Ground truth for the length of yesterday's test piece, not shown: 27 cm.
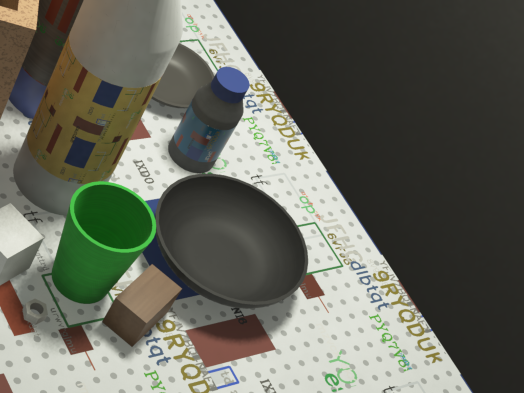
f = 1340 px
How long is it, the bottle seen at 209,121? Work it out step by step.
Distance ≈ 114.6 cm
Endpoints: (182, 168), (238, 70)
Apparent size = √((238 - 182)² + (168 - 70)²) = 113 px
Real size = distance × apparent size / focal length = 114.6 × 113 / 1340 = 9.7 cm
